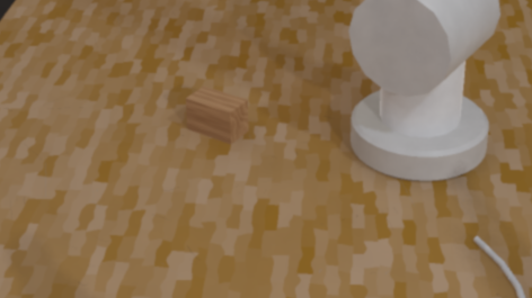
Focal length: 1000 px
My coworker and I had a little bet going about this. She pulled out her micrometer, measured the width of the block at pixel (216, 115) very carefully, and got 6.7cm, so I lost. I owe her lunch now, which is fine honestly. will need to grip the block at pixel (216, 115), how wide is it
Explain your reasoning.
Actual span = 6.7 cm, as given
Answer: 6.7 cm
